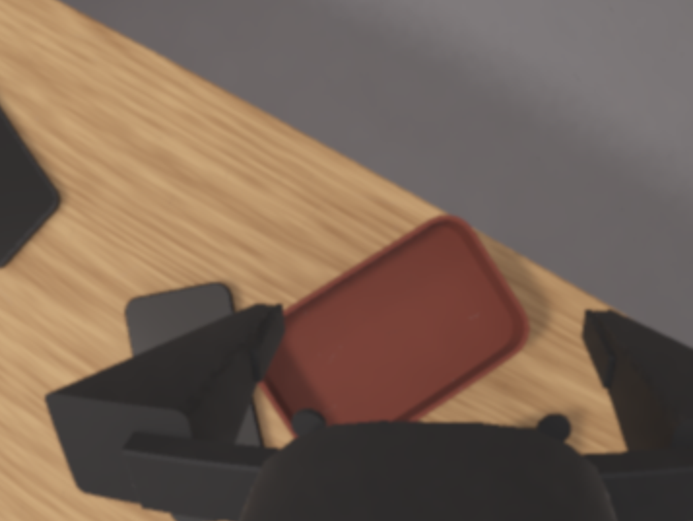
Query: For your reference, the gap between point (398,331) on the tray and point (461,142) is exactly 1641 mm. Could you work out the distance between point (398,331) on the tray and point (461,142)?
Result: 1641 mm
